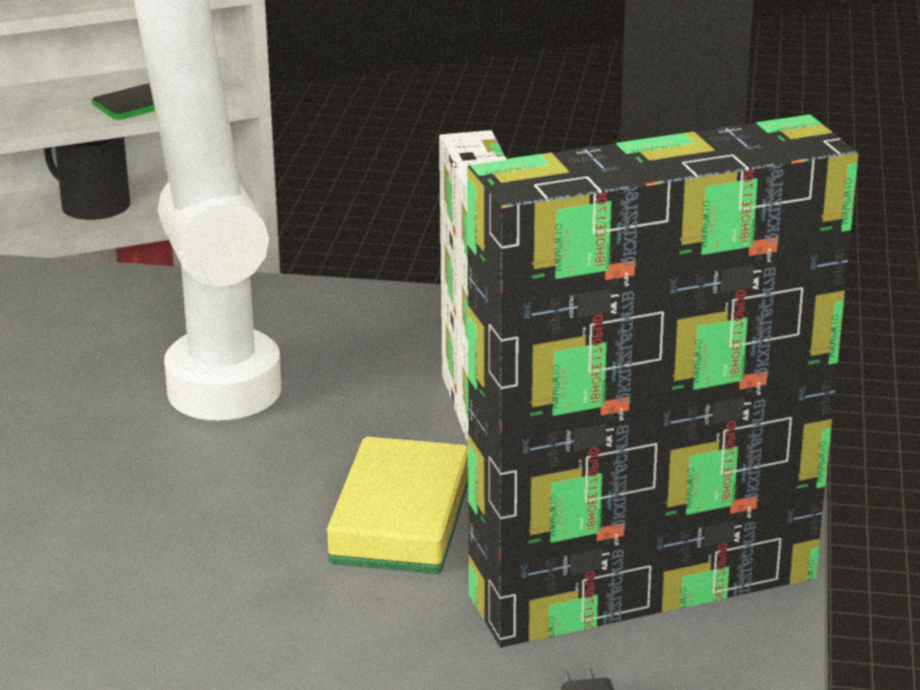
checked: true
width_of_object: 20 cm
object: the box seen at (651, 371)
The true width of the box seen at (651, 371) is 20 cm.
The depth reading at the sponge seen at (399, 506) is 117 cm.
